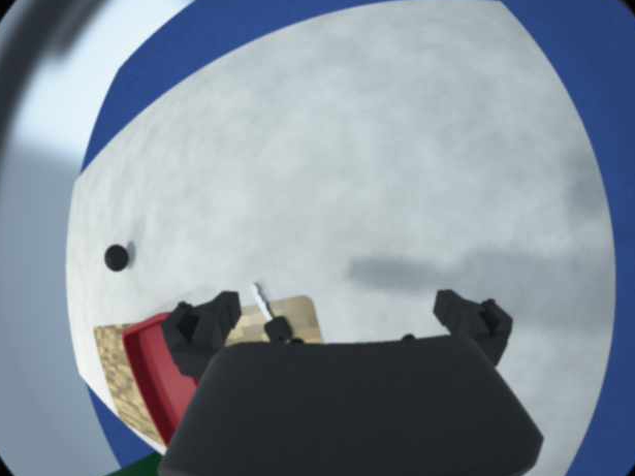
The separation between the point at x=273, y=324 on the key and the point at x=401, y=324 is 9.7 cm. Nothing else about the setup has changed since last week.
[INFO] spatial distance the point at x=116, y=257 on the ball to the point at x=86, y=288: 29 cm.
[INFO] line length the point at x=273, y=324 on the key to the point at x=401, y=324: 9.7 cm.
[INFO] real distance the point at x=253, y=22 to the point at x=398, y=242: 231.5 cm.
